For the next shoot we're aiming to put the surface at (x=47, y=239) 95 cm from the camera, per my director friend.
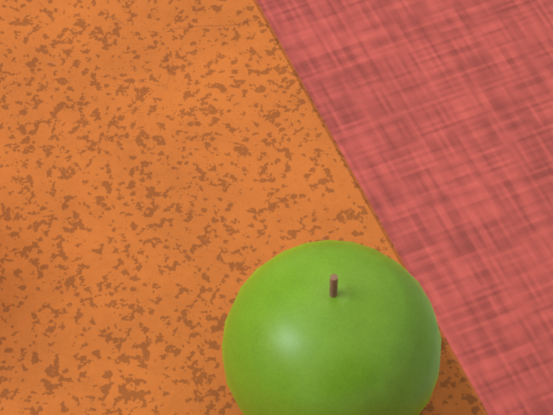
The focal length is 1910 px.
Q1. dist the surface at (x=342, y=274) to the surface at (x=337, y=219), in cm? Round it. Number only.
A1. 10

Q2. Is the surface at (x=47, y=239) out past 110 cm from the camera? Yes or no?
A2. no

